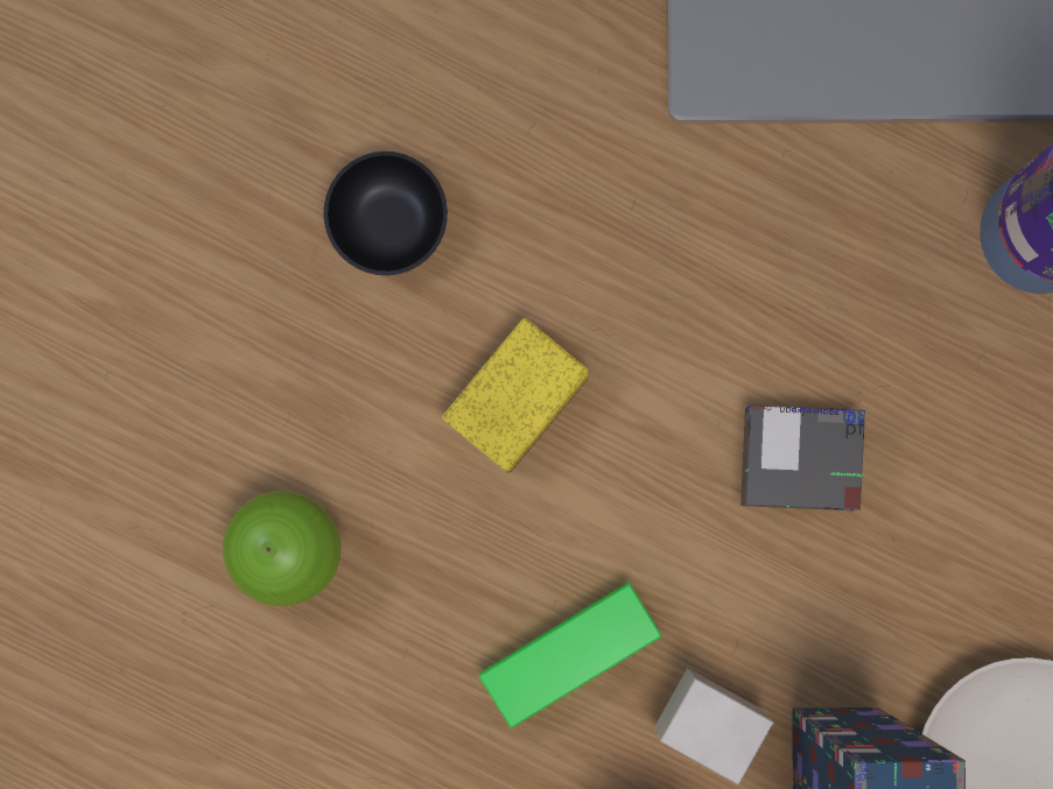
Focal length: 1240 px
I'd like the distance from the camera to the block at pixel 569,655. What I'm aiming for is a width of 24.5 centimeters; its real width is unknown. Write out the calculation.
True size ≈ 4.4 cm
Edge pixels: (553, 628), (586, 682)
Size in the image = √((586 - 553)² + (682 - 628)²) = 63 px
Depth = focal length × true size / size in the image = 1240 × 4.4 / 63 = 86.6 cm
